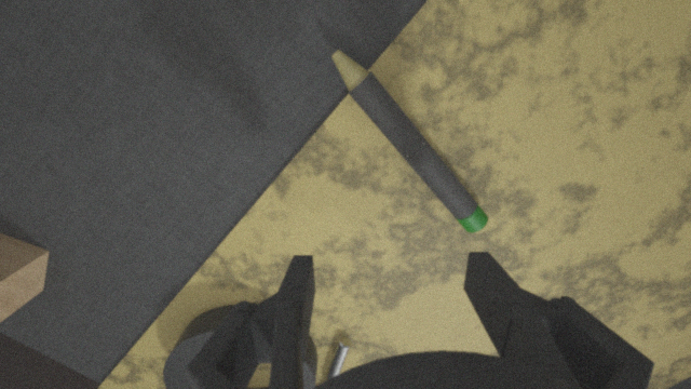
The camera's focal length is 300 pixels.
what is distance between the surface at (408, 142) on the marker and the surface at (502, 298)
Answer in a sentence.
It's about 0.087 m.
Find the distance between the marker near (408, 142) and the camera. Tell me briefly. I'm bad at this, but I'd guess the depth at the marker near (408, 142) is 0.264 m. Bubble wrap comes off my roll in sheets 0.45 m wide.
About 0.162 m from the camera.
